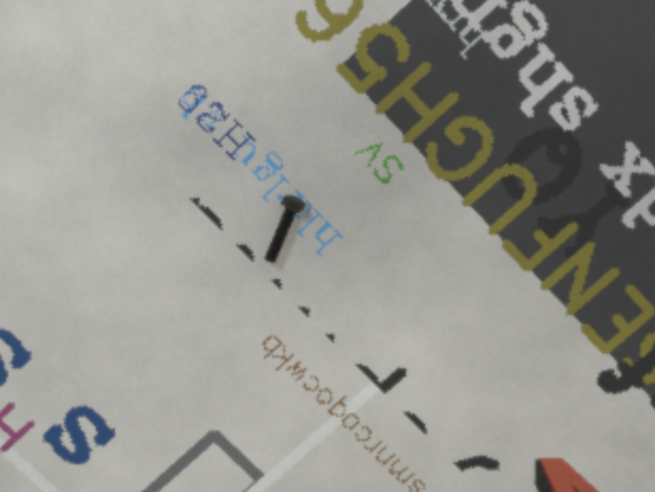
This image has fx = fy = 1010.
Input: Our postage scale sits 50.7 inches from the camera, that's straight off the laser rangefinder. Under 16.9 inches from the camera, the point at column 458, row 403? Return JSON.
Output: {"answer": true}
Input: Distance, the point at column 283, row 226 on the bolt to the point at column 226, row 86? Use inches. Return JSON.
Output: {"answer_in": 1.8}
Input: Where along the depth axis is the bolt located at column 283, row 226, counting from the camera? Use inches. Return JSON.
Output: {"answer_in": 12}
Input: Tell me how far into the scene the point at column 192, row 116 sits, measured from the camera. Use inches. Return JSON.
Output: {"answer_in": 11.7}
